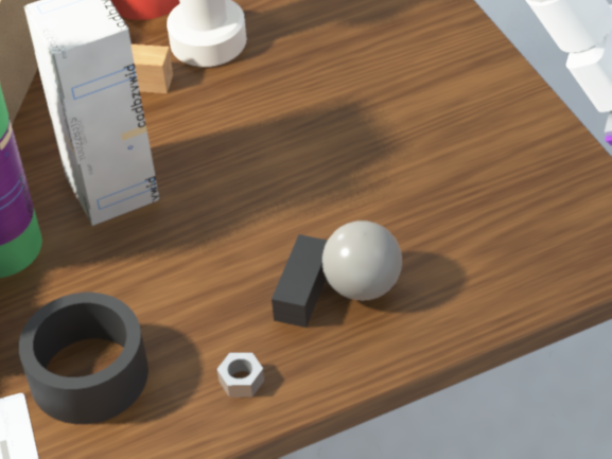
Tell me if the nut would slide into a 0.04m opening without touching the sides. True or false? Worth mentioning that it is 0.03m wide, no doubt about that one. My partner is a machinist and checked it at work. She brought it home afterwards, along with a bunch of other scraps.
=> true
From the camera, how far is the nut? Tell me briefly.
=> 1.04m.
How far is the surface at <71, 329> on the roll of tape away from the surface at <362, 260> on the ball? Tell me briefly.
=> Straight line: 0.21m.
